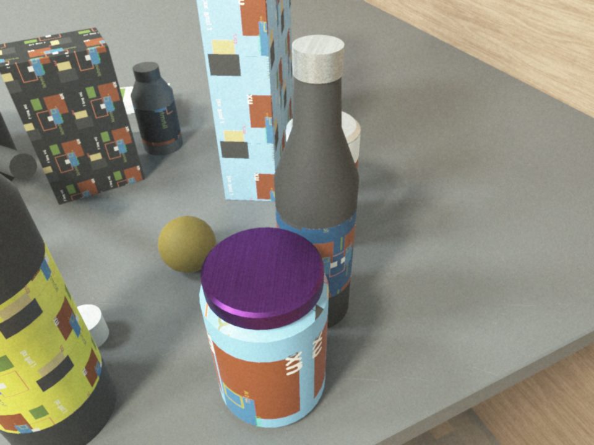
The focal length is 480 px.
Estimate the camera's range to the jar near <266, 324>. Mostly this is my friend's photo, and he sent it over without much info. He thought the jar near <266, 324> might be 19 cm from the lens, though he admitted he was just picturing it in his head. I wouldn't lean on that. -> 26.3 cm
